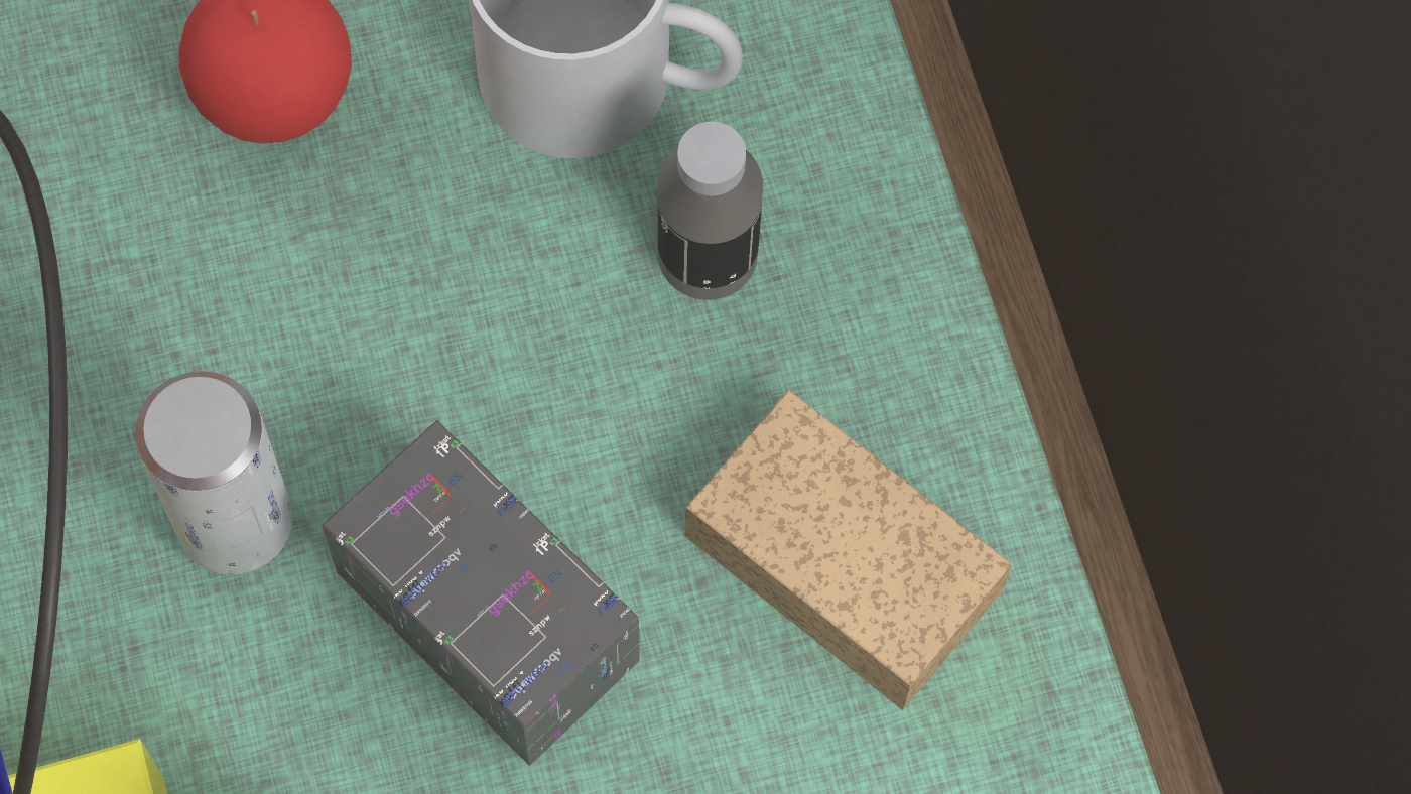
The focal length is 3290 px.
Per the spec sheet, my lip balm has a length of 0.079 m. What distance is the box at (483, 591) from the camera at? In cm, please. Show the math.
Real span ~ 14.1 cm
Edges: (372, 479), (595, 702)
Apparent span = sqrt((595 - 372)**2 + (702 - 479)**2) = 315 px
Depth = focal length * real span / apparent span = 3290 * 14.1 / 315 = 147.3 cm
